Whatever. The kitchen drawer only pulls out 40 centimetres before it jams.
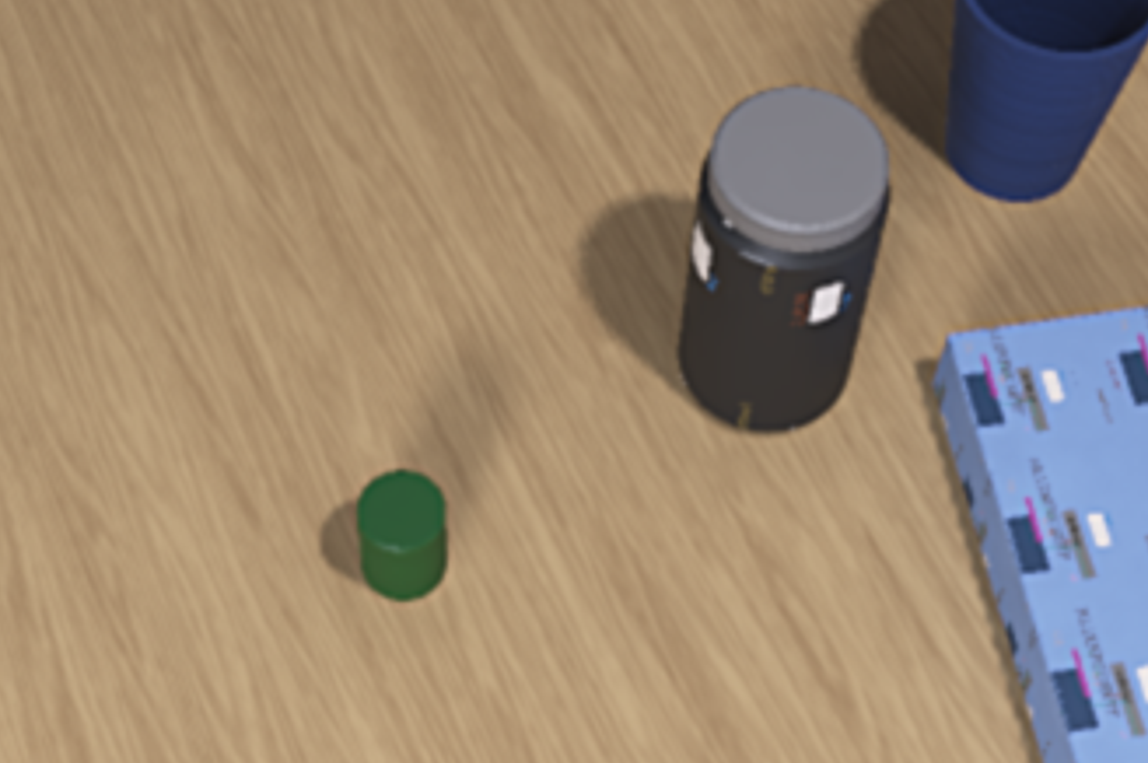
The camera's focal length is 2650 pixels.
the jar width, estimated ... 6 centimetres.
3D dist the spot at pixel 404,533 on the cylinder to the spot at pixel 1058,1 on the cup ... 33 centimetres.
